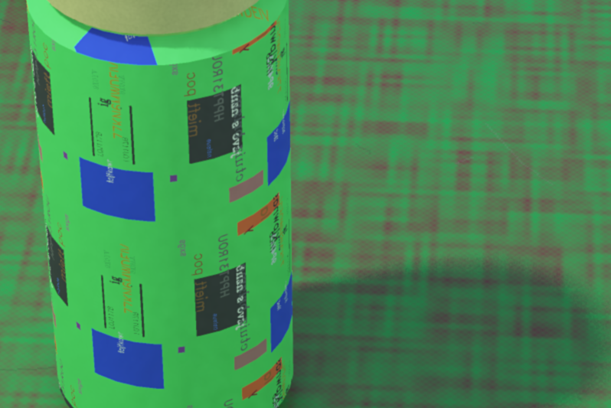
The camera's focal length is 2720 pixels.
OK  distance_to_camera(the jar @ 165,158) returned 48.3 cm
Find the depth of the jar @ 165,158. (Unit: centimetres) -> 48.3 cm
